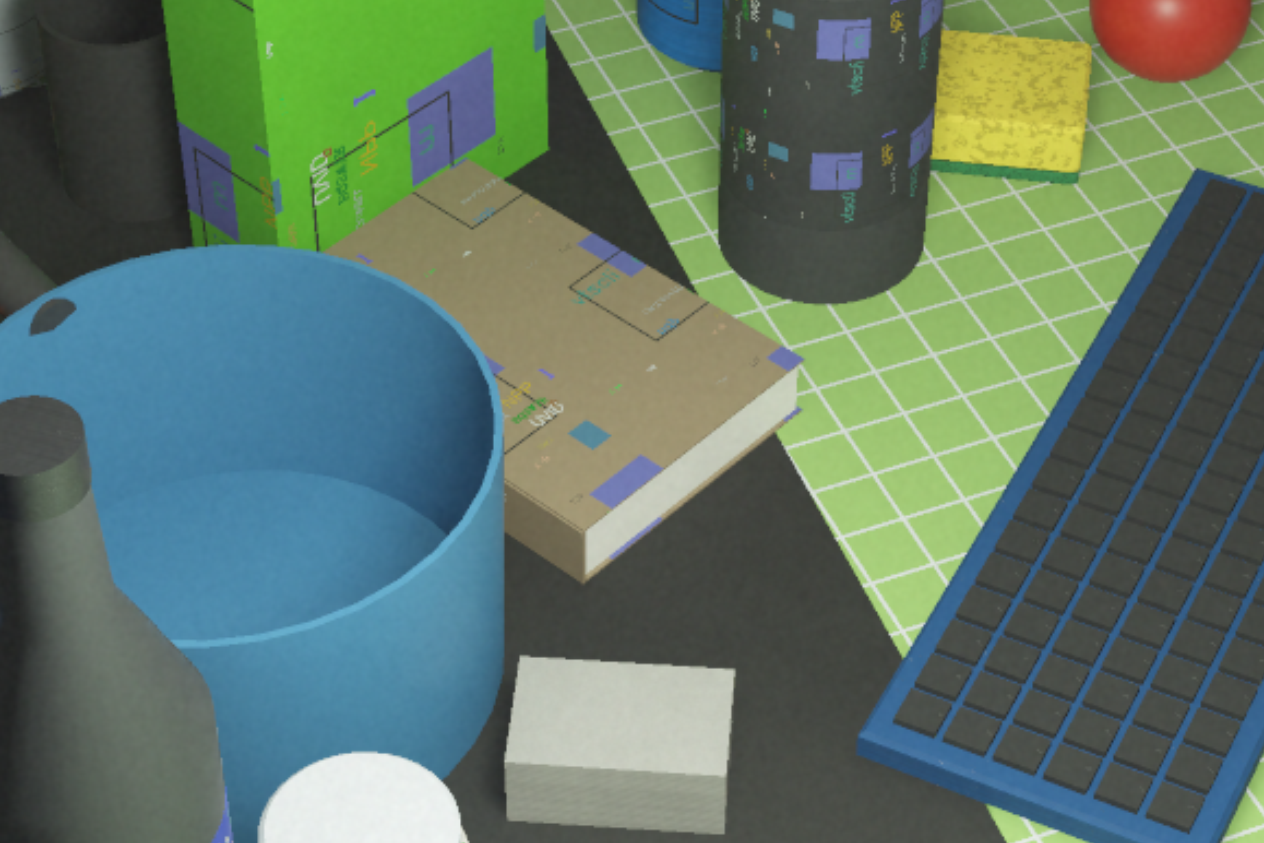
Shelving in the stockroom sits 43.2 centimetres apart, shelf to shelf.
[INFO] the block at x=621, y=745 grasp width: 7.7 centimetres
